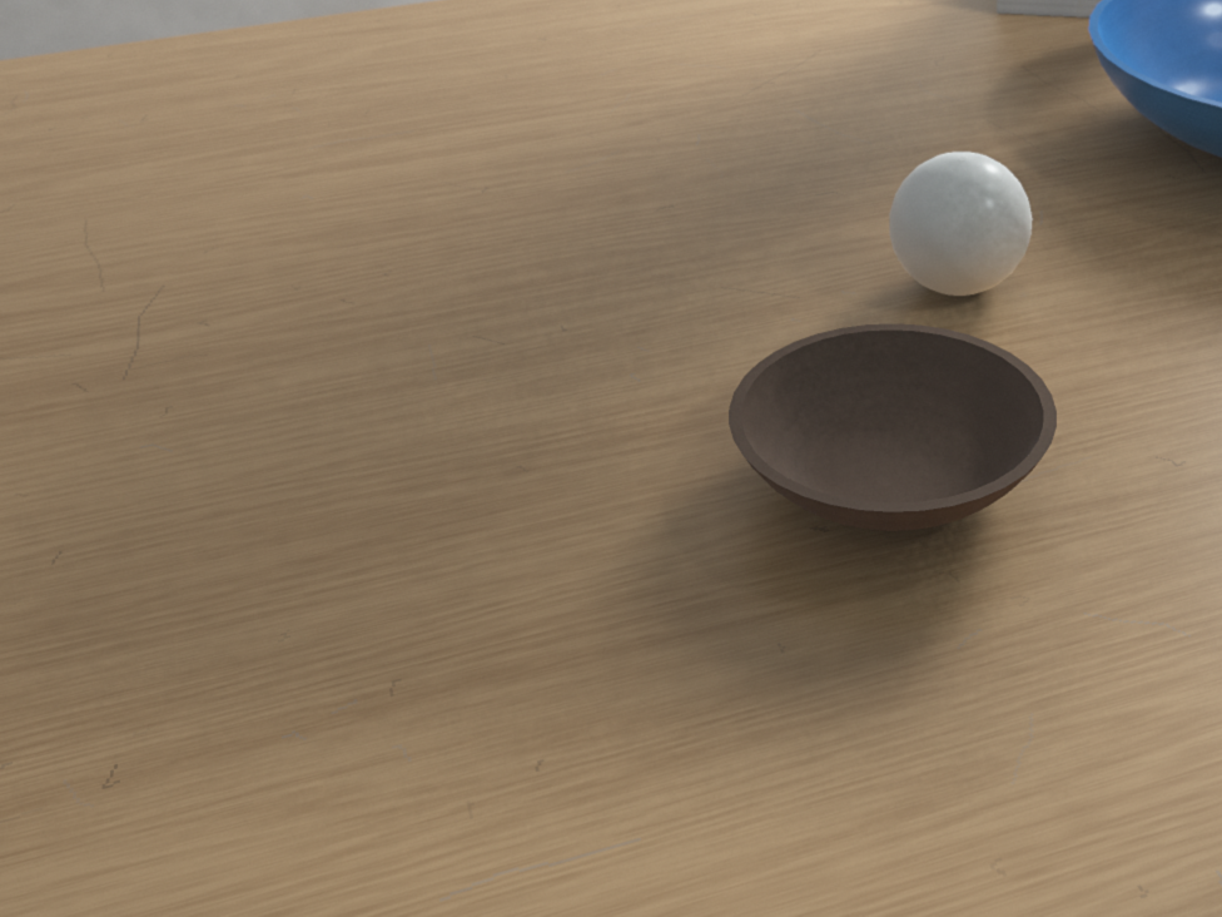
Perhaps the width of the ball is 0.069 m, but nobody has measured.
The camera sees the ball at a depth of 0.395 m.
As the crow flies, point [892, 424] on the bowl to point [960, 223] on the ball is 0.065 m.
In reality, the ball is 0.038 m wide.
